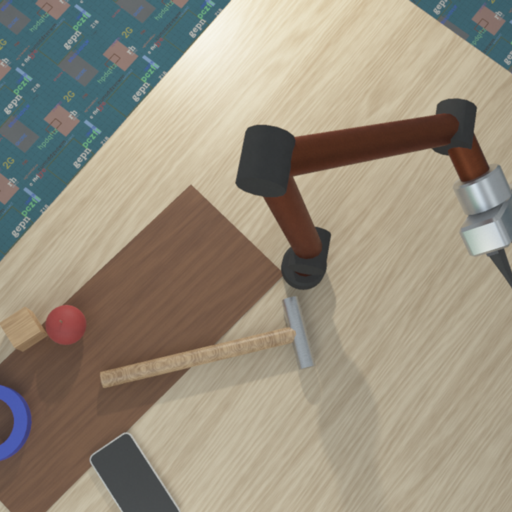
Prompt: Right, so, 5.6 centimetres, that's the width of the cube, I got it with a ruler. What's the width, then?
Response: Width-wise, the cube comes in at 5.6 centimetres.

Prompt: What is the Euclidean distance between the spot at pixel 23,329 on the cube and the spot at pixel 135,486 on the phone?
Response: The 3D distance between the spot at pixel 23,329 on the cube and the spot at pixel 135,486 on the phone comes to 32.7 centimetres.

